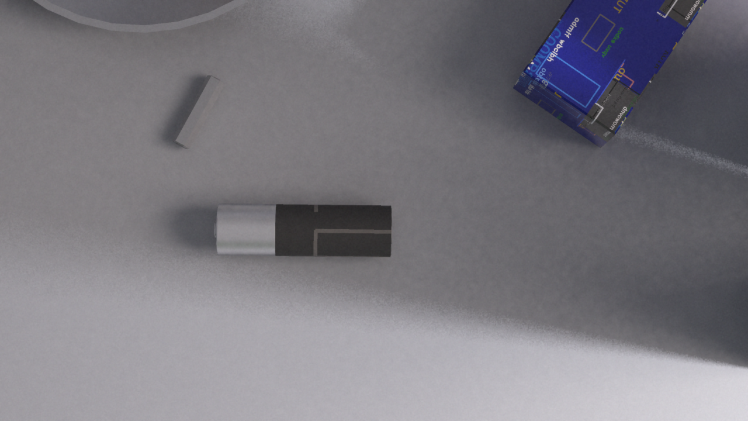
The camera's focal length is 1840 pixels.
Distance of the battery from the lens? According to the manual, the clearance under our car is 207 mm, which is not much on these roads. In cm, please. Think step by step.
Real span ≈ 2.1 cm
Endpoints: (302, 256), (303, 204)
Span in the image = √((303 - 302)² + (256 - 204)²) = 52 px
Depth = focal length × real span / span in the image = 1840 × 2.1 / 52 = 74.3 cm
